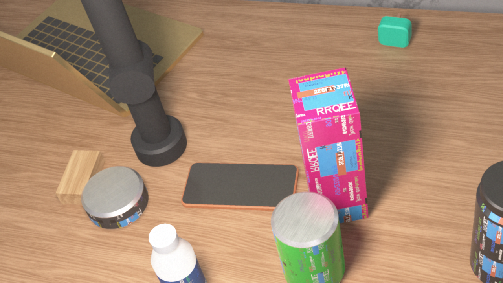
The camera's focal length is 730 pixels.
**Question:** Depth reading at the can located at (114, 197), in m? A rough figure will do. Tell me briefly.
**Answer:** It's about 0.96 metres away.

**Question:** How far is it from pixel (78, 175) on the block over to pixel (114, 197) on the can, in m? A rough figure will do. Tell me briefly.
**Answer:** They're about 0.08 metres apart.

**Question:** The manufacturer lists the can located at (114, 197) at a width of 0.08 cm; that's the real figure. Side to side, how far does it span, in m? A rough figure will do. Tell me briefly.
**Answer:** I think there's been a mix-up: it looks like 0.08 metres, not 0.08 cm.

